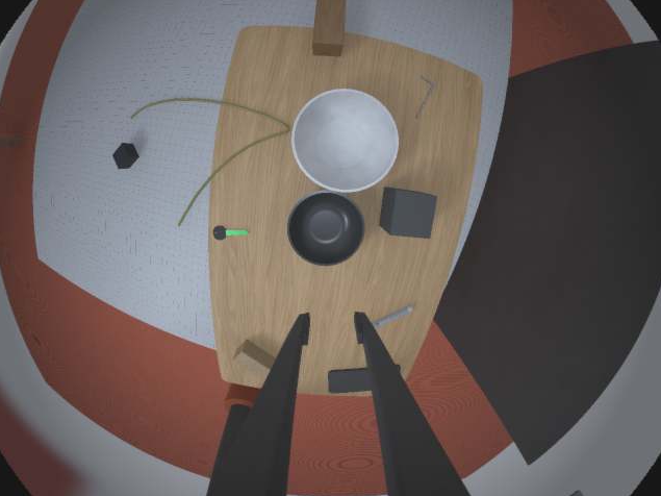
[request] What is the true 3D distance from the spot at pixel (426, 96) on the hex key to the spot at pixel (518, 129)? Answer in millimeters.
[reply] 543
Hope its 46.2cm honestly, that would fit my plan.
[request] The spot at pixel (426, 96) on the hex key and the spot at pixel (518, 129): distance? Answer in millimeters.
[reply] 543
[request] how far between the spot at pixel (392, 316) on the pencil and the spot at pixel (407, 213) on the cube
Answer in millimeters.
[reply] 181
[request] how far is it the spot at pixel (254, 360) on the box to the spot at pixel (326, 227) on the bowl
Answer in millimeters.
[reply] 246
